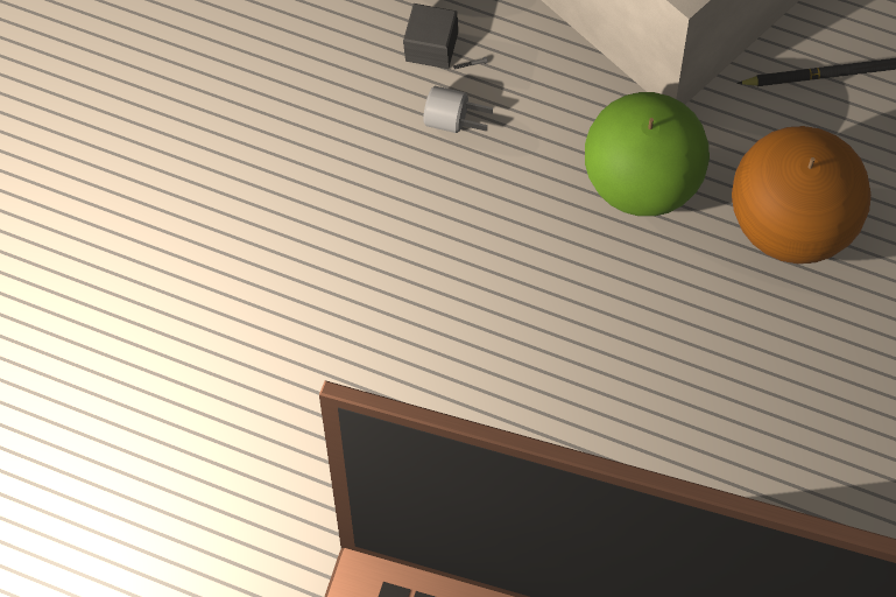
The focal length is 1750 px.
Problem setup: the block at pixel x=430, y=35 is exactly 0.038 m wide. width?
According to the information above, 0.038 m.

